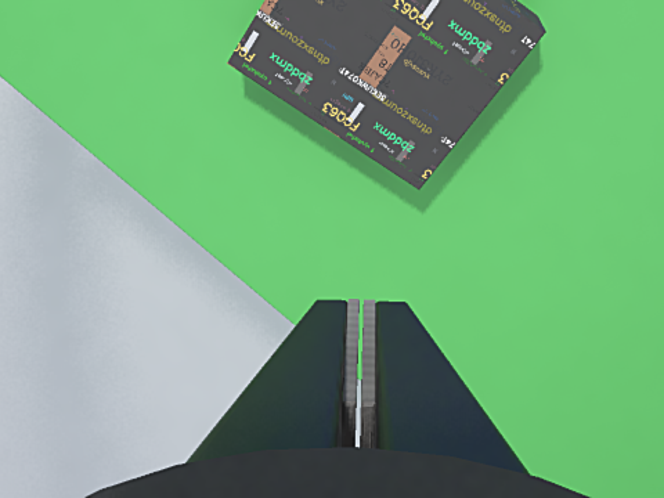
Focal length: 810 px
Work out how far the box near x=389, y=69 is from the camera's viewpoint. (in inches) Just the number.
13.1
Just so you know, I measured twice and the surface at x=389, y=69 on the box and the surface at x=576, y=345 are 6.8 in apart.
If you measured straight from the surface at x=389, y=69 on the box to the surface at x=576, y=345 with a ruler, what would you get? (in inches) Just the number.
6.8
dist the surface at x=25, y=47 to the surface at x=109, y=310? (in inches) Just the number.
38.1
